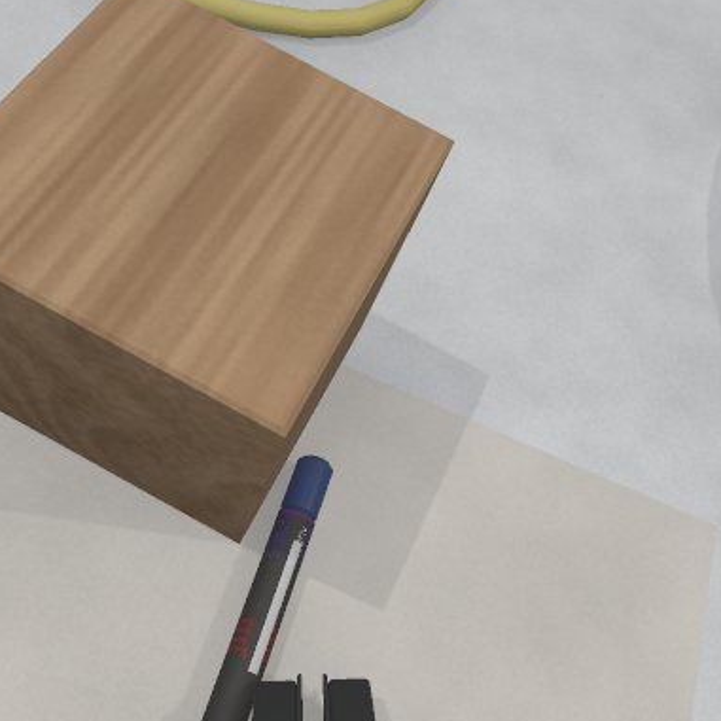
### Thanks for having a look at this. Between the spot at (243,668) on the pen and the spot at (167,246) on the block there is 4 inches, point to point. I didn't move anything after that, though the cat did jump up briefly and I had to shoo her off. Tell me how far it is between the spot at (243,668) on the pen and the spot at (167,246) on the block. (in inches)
It's 4 inches, as stated.

